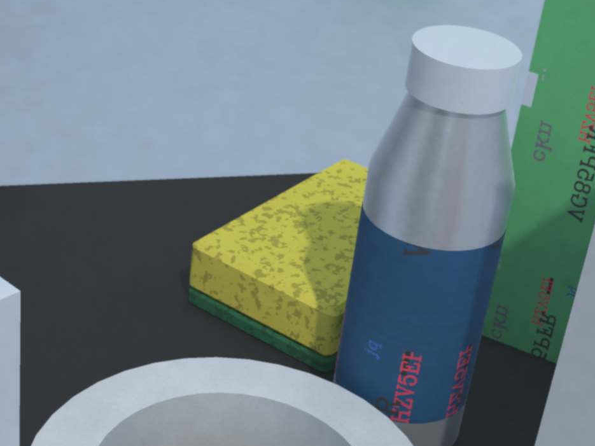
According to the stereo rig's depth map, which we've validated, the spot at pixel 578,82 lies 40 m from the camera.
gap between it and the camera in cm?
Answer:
Roughly 40 cm. The 40 m figure must have the wrong number or unit.
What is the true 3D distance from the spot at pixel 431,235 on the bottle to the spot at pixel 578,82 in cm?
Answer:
8.5 cm
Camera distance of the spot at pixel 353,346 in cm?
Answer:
38.3 cm
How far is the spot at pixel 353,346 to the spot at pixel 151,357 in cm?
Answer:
7.7 cm
